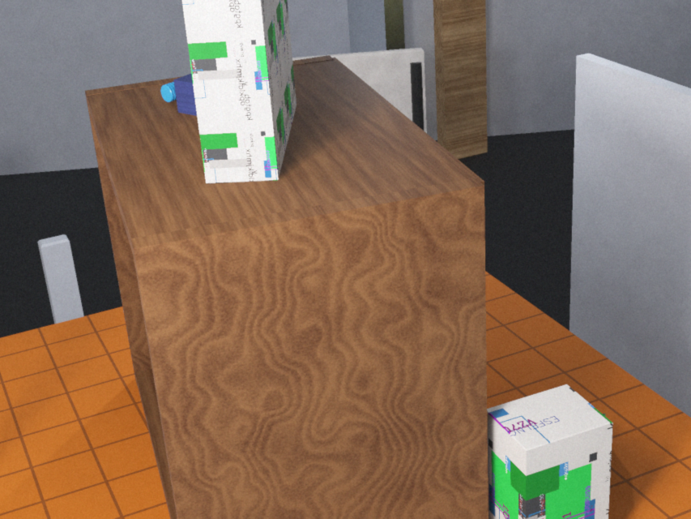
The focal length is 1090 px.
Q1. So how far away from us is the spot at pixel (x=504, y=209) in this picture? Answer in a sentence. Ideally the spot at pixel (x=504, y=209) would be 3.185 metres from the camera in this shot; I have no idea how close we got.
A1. Along the camera's viewing axis, the spot at pixel (x=504, y=209) is 3.818 metres out.

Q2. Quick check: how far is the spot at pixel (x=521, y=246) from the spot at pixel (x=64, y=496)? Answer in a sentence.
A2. From the spot at pixel (x=521, y=246) to the spot at pixel (x=64, y=496) it is 2.711 metres.

